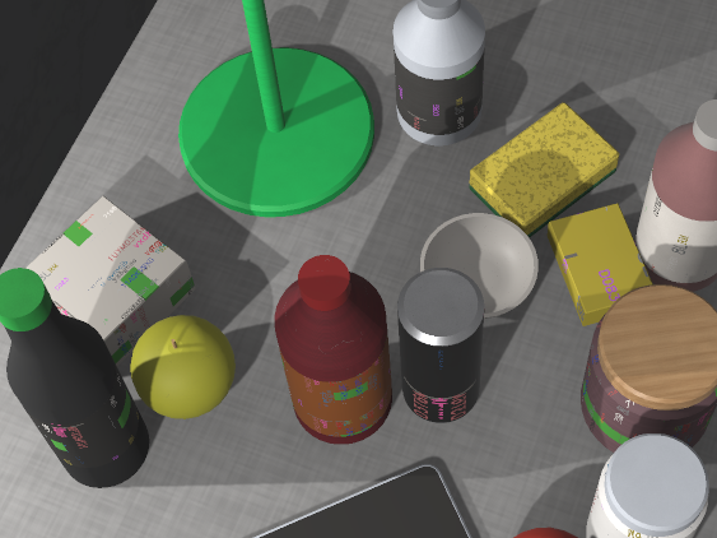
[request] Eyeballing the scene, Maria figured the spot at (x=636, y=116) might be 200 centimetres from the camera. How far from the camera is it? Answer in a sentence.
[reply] The z-distance from the camera to the spot at (x=636, y=116) is 108 centimetres.
